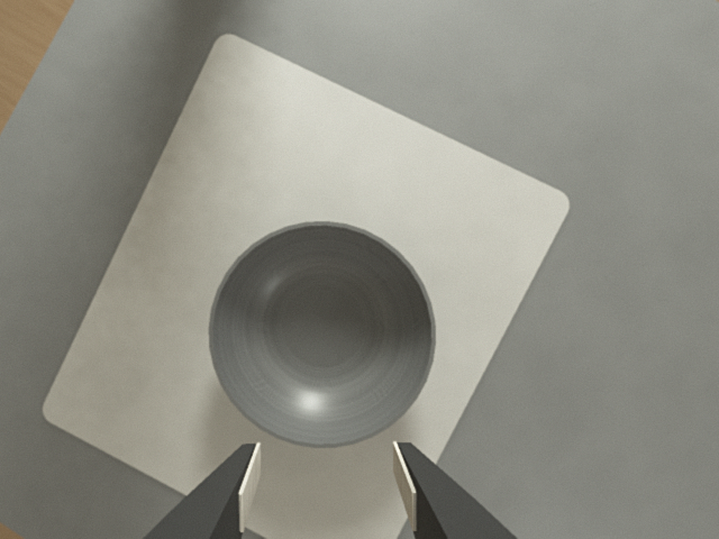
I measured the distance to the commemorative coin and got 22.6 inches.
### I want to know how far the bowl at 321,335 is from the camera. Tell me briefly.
Its depth is about 13.1 inches.

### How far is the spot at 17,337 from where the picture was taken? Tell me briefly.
I'd say 12.9 inches.

